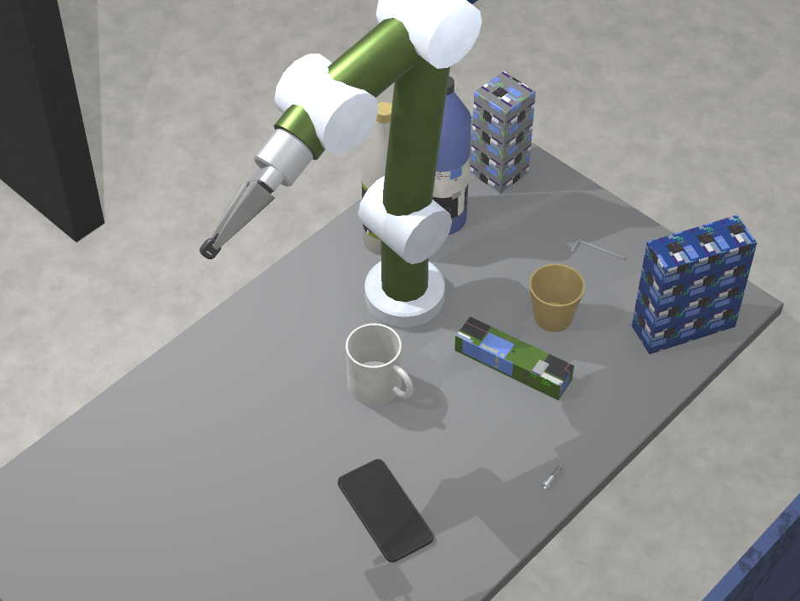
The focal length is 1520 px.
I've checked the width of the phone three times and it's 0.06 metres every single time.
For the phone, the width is 0.06 metres.
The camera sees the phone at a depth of 1.74 metres.
